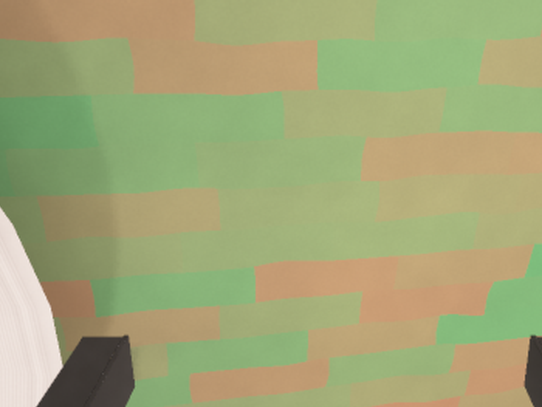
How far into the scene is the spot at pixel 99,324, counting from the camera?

~18.5 centimeters.

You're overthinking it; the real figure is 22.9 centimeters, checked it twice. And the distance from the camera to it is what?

22.9 centimeters.

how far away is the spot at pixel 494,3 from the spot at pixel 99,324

~17.3 centimeters.

